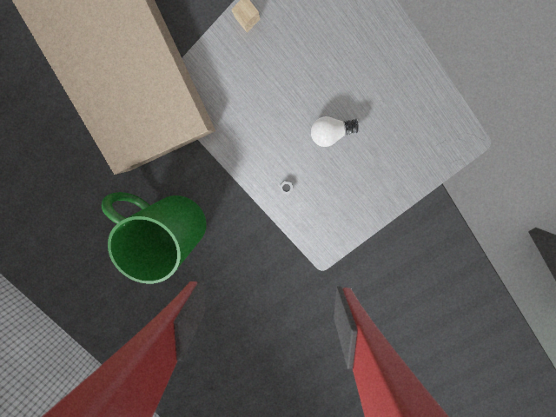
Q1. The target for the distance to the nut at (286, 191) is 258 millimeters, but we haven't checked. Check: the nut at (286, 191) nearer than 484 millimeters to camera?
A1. Yes.

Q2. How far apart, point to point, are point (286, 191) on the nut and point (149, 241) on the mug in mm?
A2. About 189 millimeters.

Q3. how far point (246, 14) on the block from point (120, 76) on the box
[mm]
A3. About 149 millimeters.

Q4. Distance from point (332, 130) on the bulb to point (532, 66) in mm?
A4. About 1224 millimeters.

